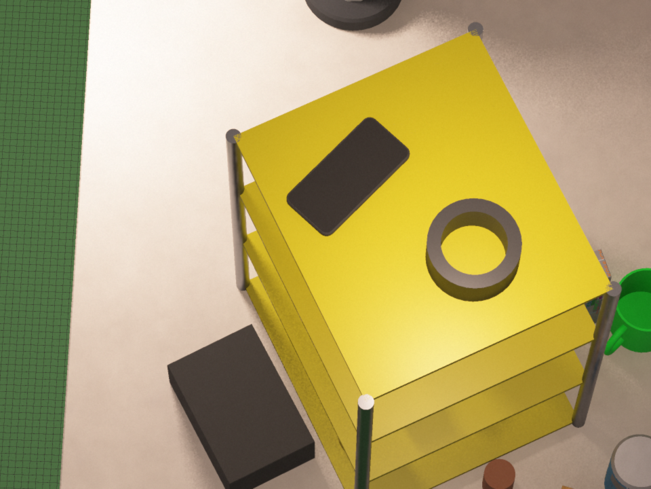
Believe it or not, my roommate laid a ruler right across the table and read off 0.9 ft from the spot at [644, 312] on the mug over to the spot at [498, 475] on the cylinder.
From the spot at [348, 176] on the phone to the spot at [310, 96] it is 1.8 ft.
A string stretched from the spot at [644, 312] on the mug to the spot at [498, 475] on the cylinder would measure 0.9 ft.
